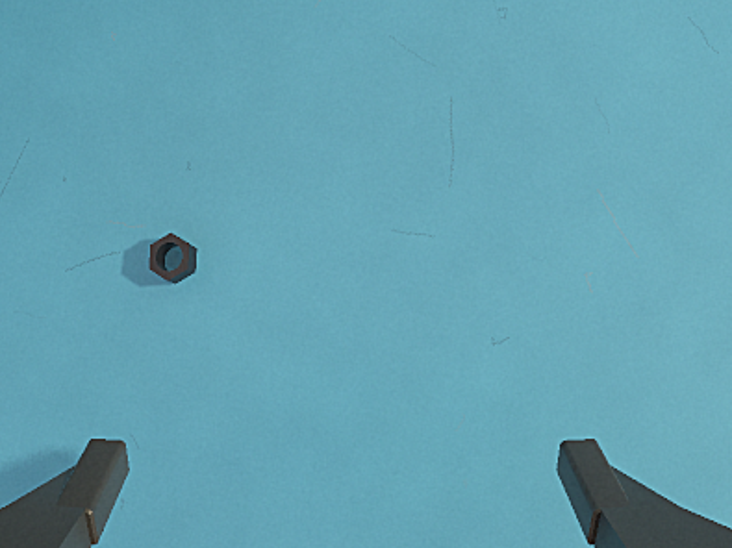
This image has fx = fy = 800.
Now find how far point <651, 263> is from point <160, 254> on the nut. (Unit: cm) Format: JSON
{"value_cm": 15}

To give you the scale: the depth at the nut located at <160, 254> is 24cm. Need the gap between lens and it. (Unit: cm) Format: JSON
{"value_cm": 24}

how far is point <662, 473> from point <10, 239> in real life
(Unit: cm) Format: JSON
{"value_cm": 22}

